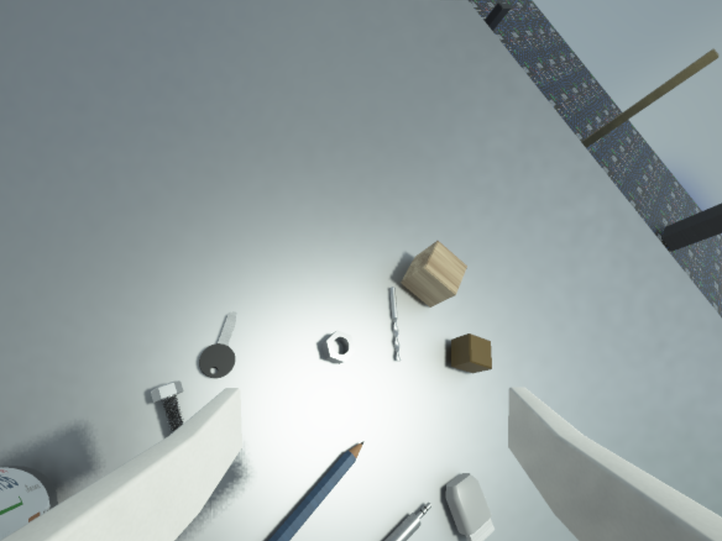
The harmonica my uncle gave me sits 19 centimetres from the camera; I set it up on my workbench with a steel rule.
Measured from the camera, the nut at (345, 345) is 25 centimetres away.
